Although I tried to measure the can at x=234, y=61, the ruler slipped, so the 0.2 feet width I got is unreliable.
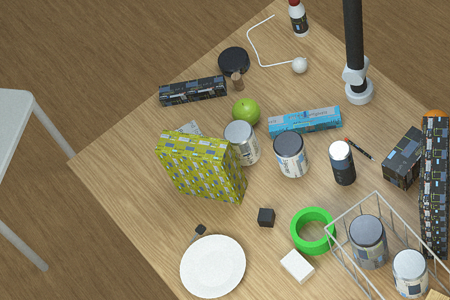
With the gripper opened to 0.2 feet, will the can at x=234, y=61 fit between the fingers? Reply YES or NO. NO
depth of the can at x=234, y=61 7.2 feet
